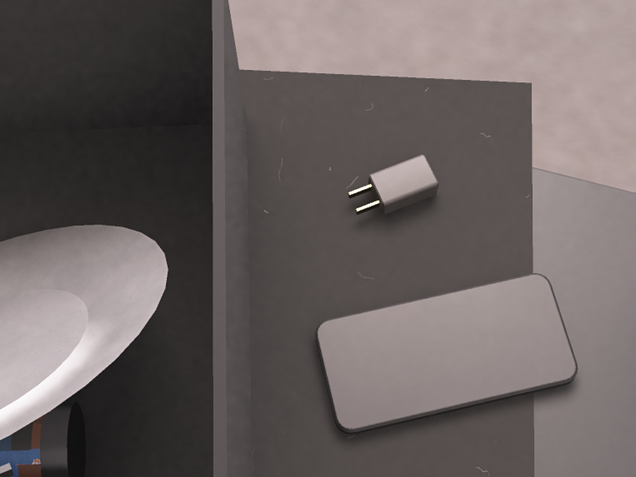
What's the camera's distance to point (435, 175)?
835 mm

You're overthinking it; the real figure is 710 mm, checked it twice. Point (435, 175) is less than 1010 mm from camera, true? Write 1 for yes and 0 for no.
1

